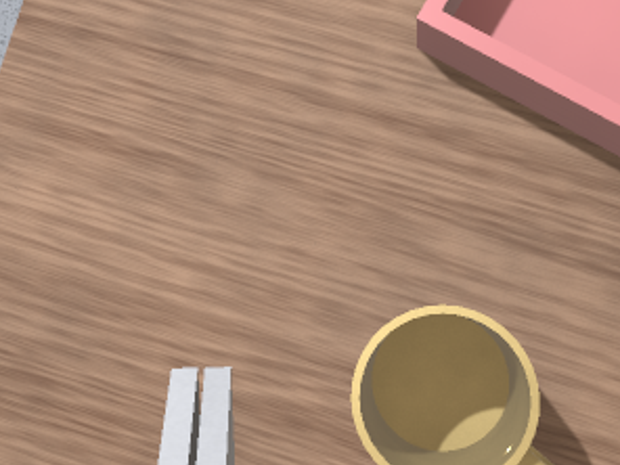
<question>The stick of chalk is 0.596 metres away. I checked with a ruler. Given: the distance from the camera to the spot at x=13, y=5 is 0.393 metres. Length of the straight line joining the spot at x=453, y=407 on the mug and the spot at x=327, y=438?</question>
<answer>0.045 metres</answer>
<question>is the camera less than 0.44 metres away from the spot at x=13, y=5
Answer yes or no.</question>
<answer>Yes.</answer>
